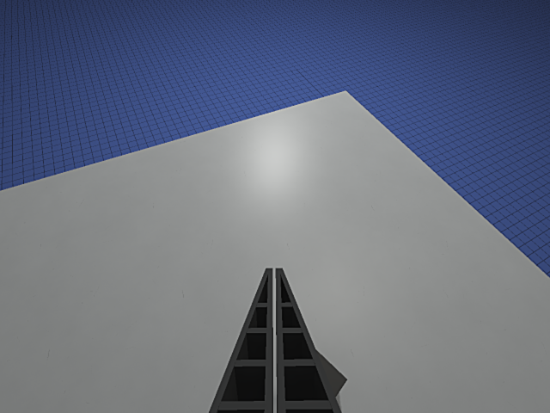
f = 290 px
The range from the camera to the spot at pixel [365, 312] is 15 in.
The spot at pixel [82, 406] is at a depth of 12.3 in.
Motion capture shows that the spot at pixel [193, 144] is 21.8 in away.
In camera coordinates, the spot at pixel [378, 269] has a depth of 16.5 in.
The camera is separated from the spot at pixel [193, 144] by 21.8 in.
